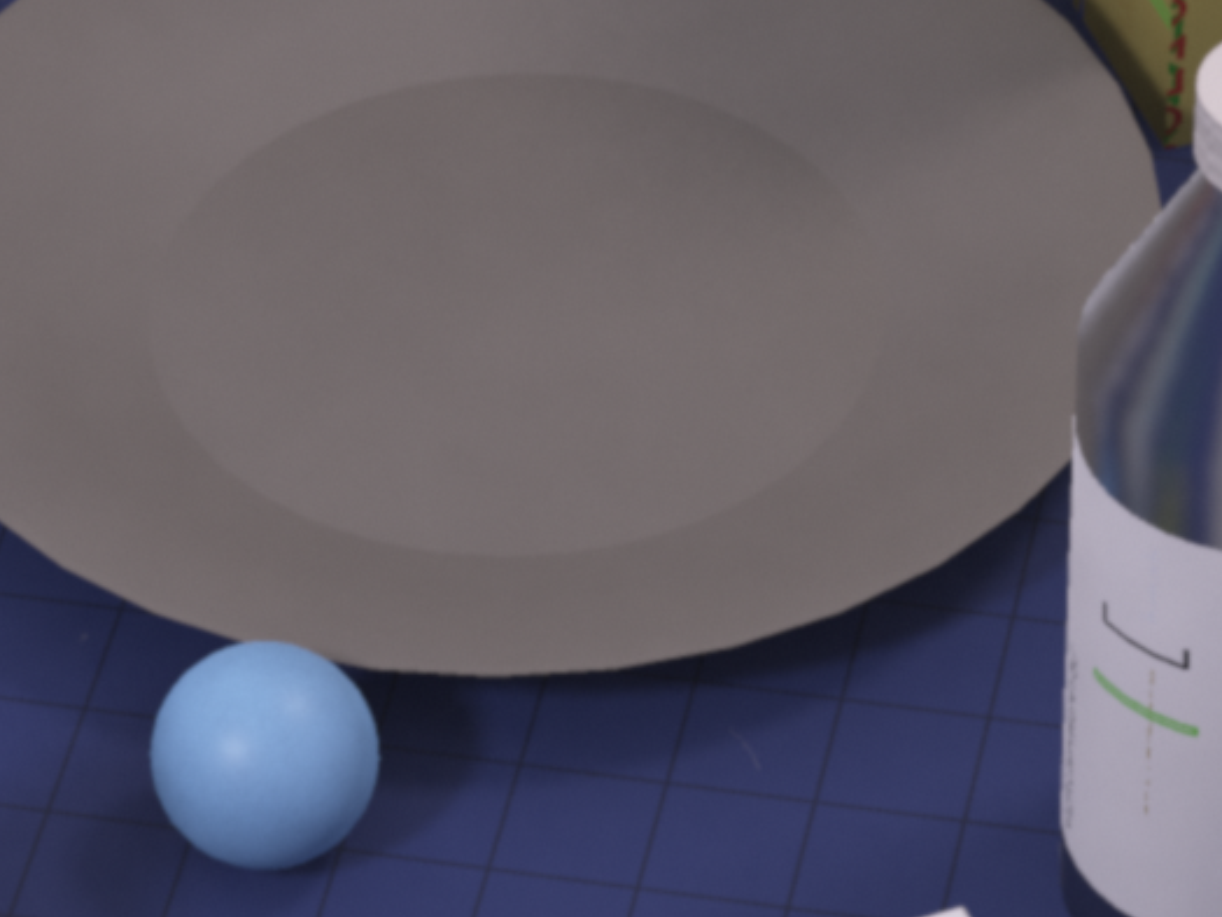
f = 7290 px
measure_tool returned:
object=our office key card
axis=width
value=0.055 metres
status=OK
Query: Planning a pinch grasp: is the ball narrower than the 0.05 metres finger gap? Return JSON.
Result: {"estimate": true}
